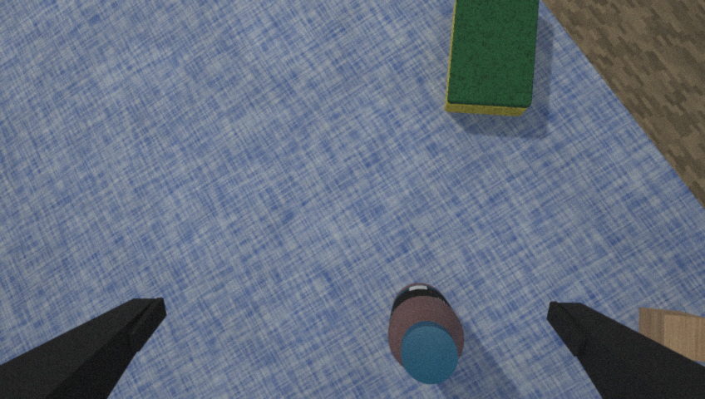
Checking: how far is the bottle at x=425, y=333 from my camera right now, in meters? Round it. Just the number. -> 0.2
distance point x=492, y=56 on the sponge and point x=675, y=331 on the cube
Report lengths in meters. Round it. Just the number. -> 0.24
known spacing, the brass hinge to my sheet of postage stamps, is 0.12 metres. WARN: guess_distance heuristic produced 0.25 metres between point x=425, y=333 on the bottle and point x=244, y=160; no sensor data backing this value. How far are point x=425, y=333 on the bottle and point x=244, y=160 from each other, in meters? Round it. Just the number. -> 0.23
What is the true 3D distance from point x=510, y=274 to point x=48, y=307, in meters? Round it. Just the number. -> 0.43
